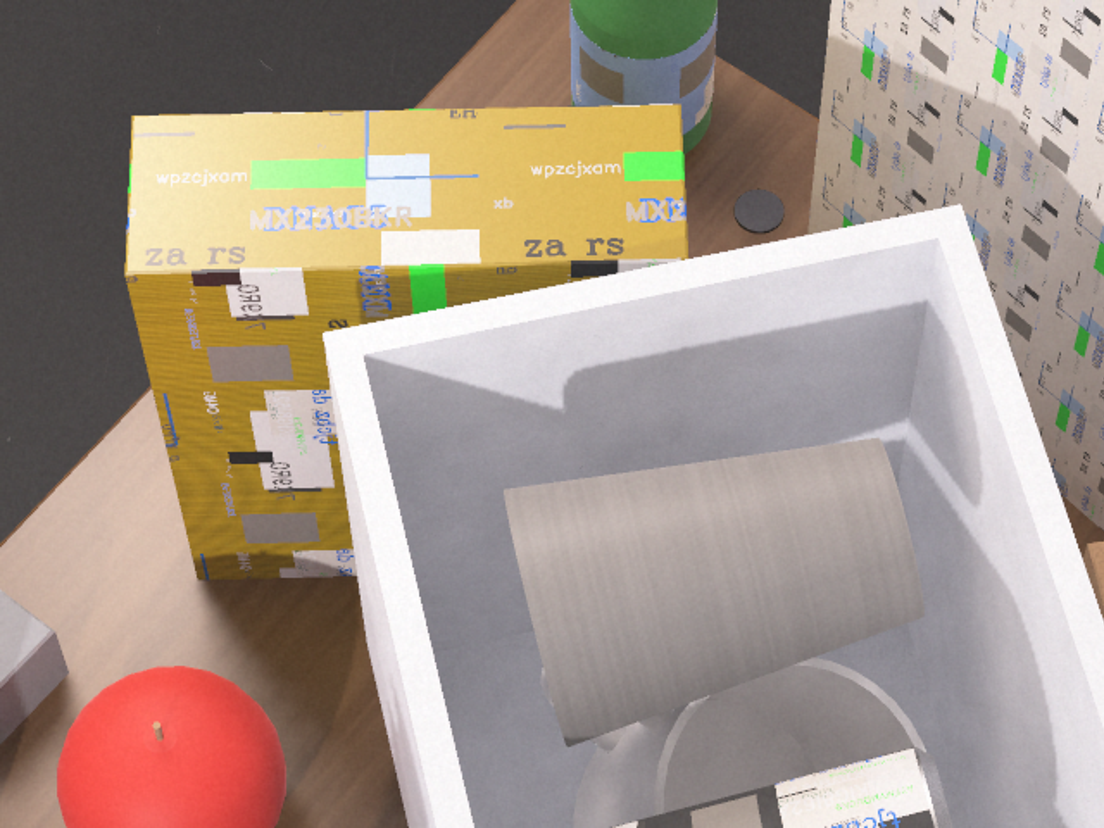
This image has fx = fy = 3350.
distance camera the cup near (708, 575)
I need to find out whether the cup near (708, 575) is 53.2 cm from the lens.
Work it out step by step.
Actual span: about 6.5 cm
Opposite edges: (692, 464), (746, 680)
Span in pixels = sqrt((746 - 692)^2 + (680 - 464)^2) = 223 px
Depth = focal length * actual span / span in pixels = 3350 * 6.5 / 223 = 97.6 cm
